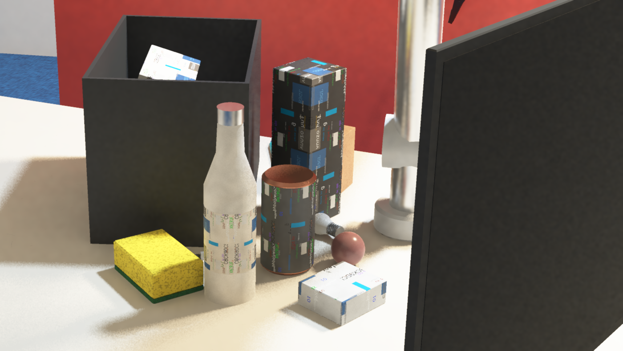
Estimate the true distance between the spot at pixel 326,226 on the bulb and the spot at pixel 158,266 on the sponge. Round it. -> About 25 centimeters.
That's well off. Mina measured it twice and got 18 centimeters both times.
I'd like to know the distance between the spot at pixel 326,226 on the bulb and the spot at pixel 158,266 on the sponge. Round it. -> That's given as 18 centimeters.
